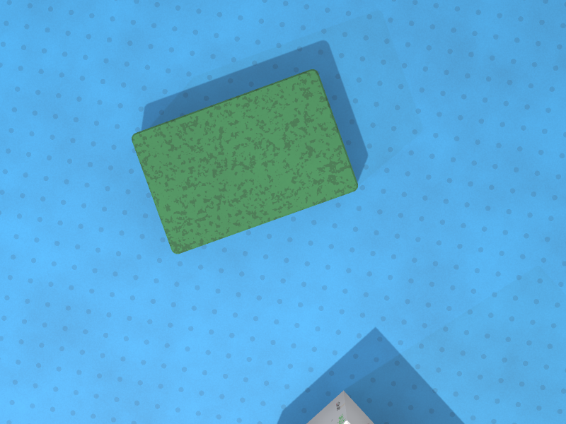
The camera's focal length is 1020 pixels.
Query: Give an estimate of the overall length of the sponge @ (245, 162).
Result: ~11 cm
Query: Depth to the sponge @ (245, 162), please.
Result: ~57.2 cm
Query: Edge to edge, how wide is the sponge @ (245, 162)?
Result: ~7.2 cm
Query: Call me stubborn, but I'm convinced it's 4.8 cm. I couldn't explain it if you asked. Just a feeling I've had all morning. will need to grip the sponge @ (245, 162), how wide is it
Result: ~7.2 cm
